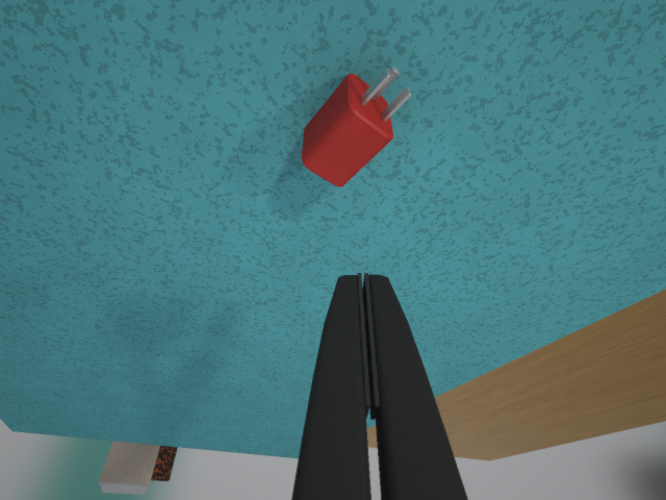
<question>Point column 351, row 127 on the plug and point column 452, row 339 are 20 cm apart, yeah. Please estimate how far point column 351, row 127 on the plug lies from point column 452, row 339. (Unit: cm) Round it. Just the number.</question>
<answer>20</answer>
